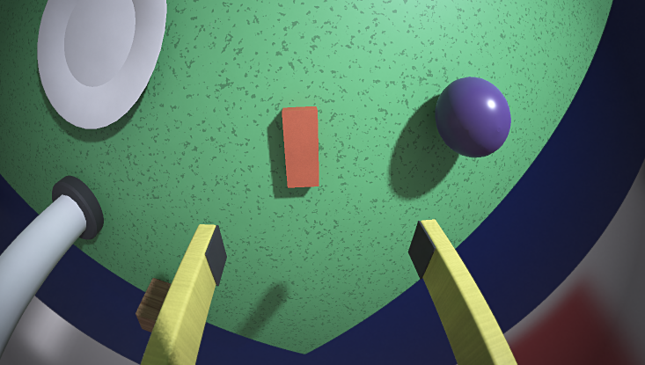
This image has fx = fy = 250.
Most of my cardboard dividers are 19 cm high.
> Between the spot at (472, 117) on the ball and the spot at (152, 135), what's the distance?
26.7 cm
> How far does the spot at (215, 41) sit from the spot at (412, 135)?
18.7 cm
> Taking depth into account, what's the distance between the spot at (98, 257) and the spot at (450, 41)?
51.8 cm
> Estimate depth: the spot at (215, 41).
16.2 cm
